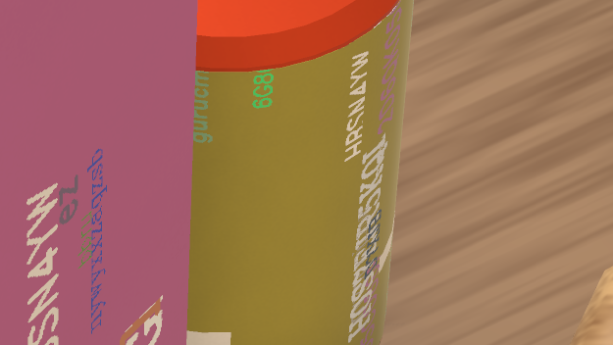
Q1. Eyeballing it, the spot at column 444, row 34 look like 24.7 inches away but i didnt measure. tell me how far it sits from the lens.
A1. Roughly 32.7 inches

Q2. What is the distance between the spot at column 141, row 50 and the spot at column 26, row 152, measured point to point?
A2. Roughly 1.2 inches

